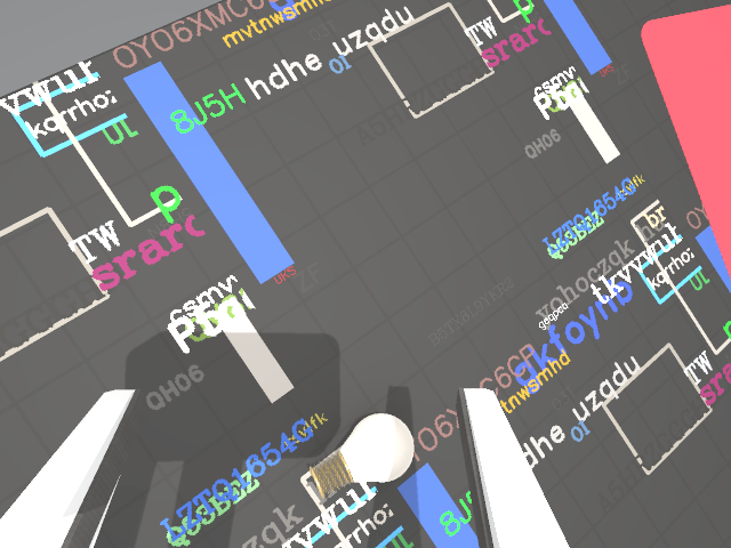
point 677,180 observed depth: 243 mm
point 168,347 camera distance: 176 mm
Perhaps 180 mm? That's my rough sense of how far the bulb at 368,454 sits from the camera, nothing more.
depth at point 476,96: 222 mm
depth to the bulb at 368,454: 168 mm
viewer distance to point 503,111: 224 mm
